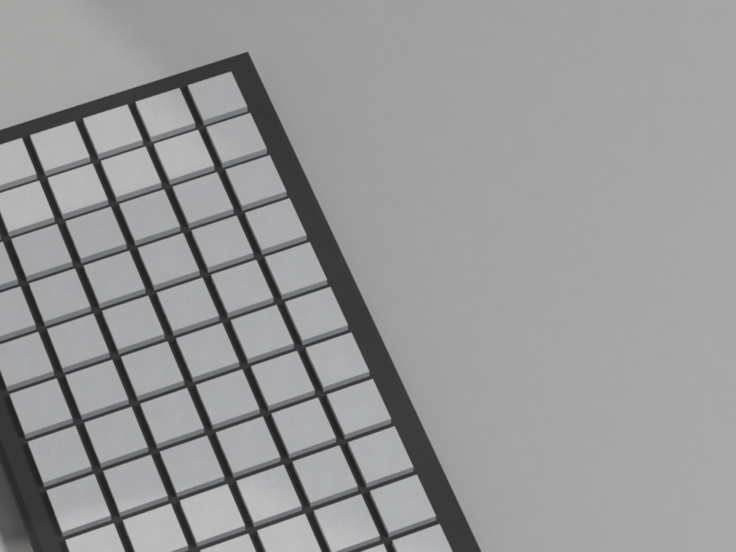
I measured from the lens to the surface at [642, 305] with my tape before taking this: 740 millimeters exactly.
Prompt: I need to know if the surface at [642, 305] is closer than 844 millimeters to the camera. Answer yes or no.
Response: yes

